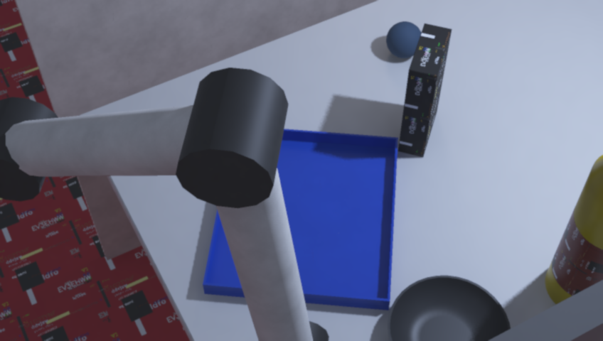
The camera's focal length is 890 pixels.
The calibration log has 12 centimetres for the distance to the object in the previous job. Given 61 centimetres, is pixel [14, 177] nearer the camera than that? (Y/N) N.
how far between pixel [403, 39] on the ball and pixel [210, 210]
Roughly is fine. Around 40 centimetres.
